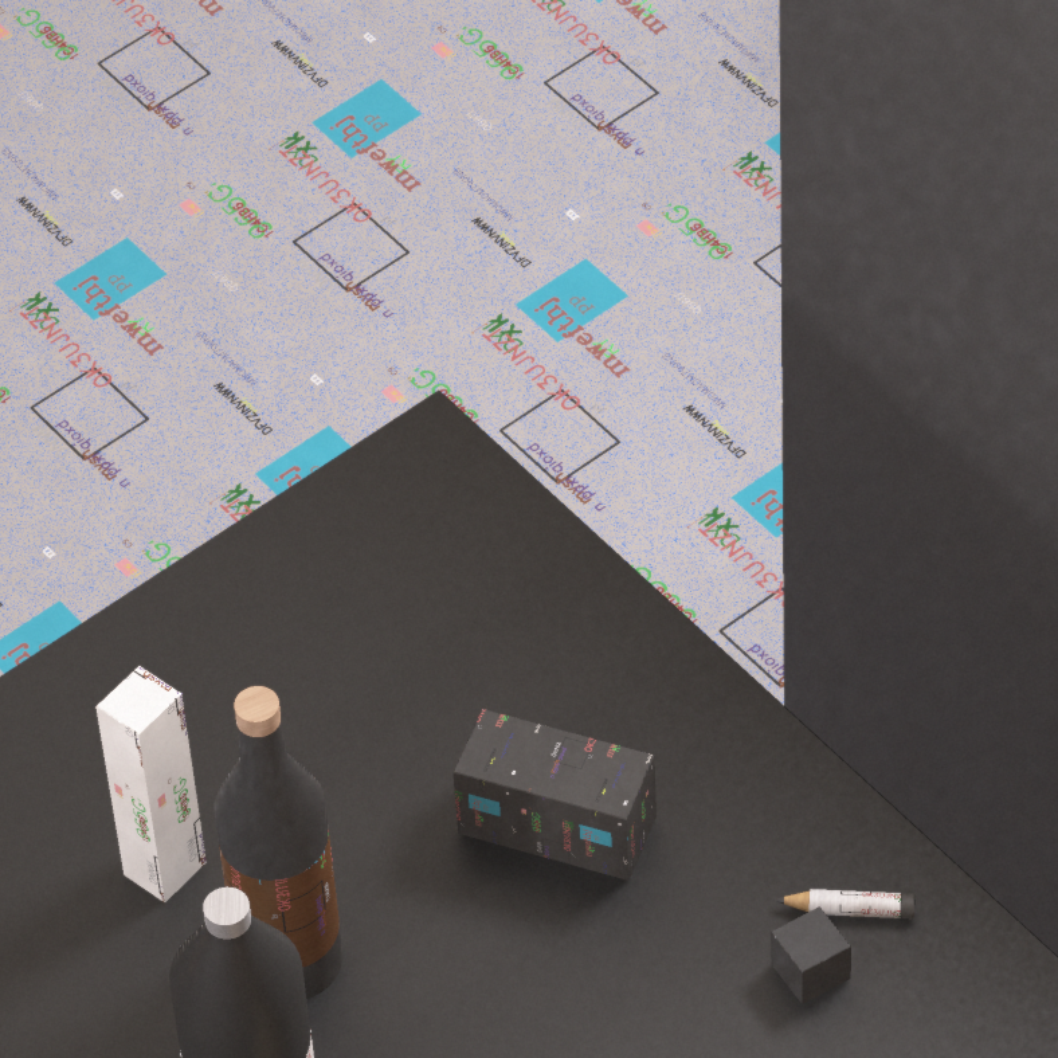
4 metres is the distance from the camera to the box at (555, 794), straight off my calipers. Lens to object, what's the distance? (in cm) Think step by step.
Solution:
Distance from the camera = 400.0 cm (your figure)
Answer: 400.0 cm
